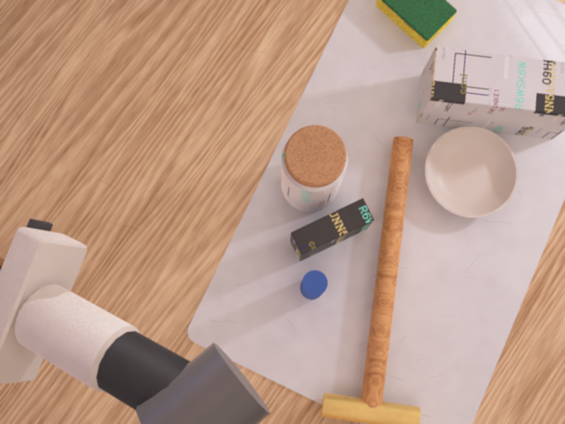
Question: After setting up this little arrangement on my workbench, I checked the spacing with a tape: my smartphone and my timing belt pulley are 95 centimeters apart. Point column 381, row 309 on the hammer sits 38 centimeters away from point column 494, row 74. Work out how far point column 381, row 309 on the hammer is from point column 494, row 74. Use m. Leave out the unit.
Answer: 0.38

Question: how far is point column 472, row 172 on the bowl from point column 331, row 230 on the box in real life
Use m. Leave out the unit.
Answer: 0.268

